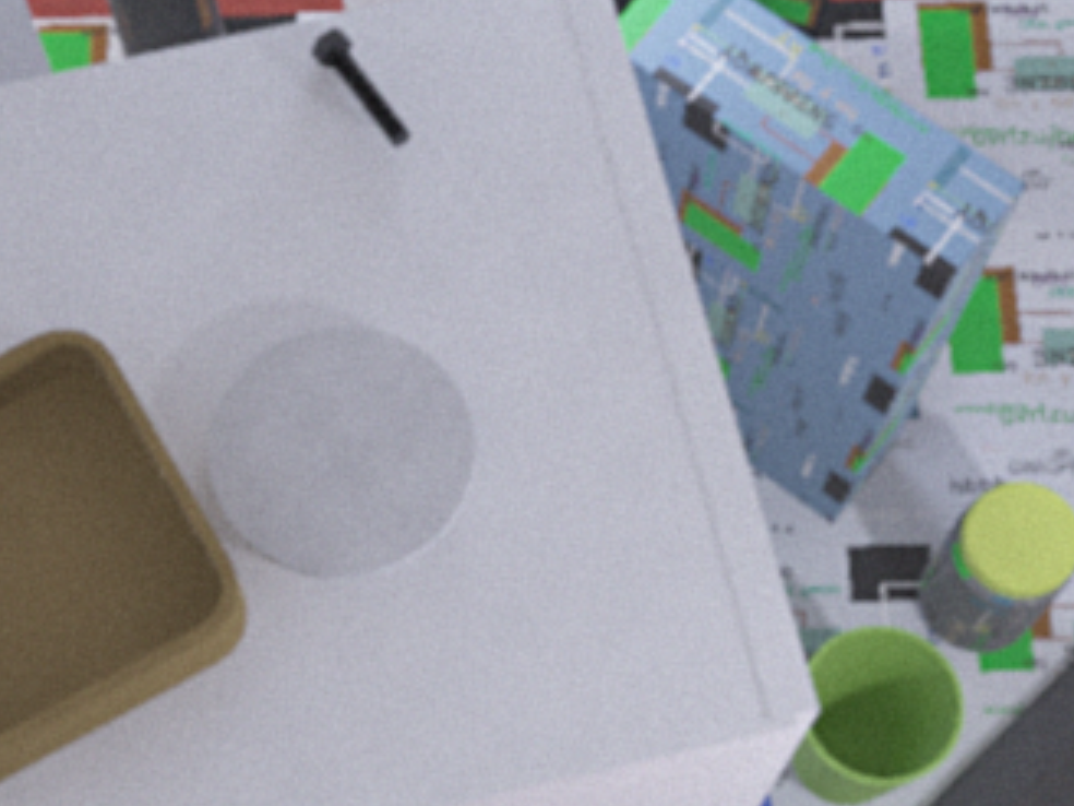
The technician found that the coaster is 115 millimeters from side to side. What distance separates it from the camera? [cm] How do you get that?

Physical span: about 11.5 cm (from the question)
Edge pixels: (211, 453), (473, 453)
Apparent span = 473 - 211 = 262 px
Focal length: about 2000 px
Depth = focal length * physical span / apparent span = 2000 * 11.5 / 262 = 87.8 cm
